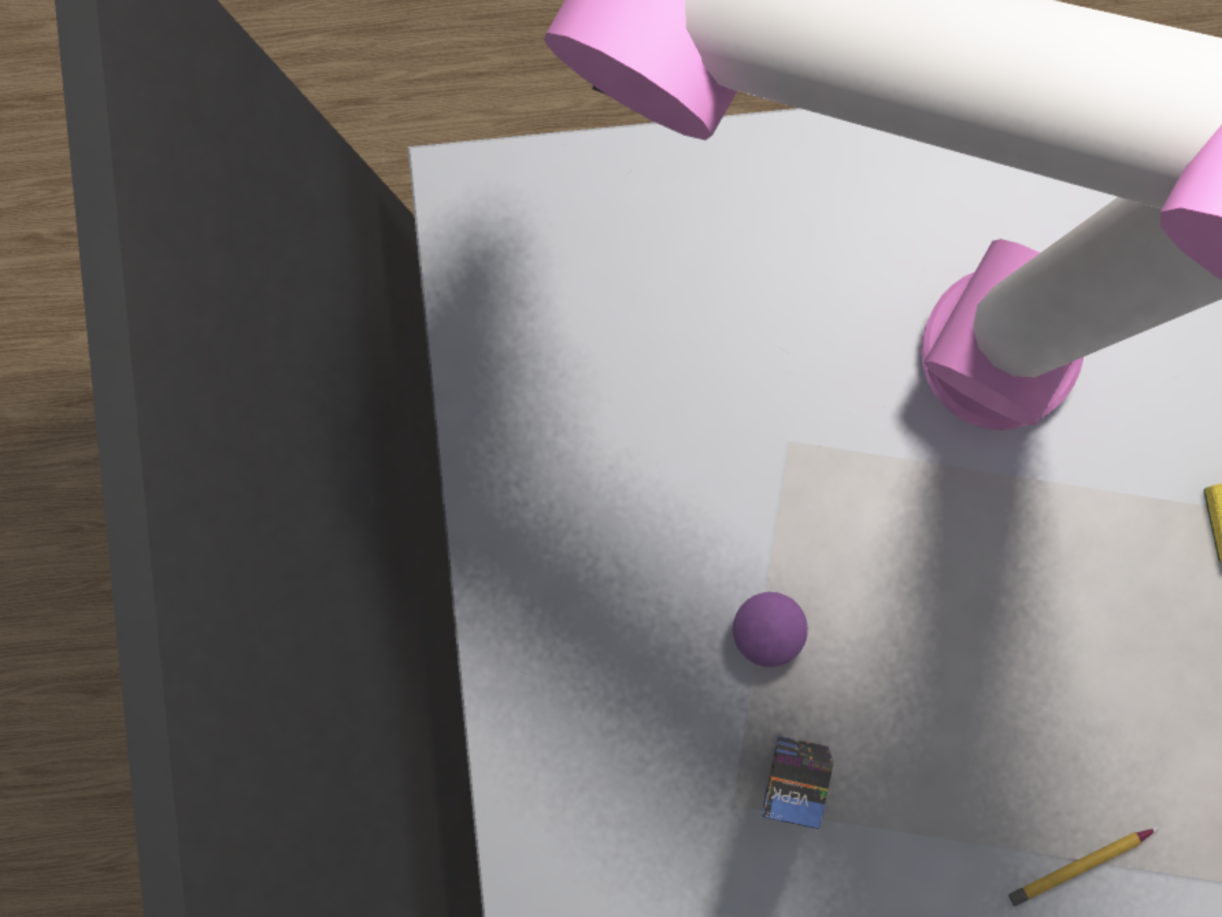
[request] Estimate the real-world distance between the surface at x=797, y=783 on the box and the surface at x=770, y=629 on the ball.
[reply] 0.17 m
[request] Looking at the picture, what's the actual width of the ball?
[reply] 0.05 m
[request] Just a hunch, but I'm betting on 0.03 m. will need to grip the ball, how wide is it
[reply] 0.05 m
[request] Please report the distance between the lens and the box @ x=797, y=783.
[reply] 1.37 m
